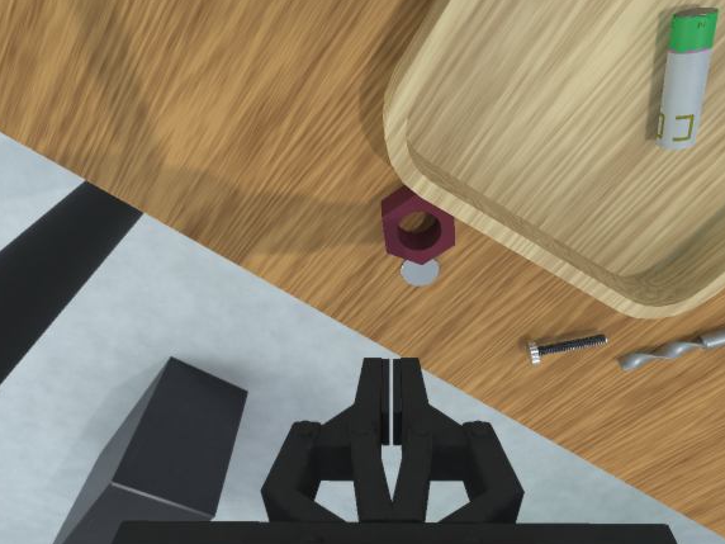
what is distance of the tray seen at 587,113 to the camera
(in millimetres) 197 millimeters
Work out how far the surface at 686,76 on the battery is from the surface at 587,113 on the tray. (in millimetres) 36 millimeters
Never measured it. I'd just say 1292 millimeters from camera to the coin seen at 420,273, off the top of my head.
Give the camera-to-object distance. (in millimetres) 245 millimeters
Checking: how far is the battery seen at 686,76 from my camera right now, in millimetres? 175 millimeters
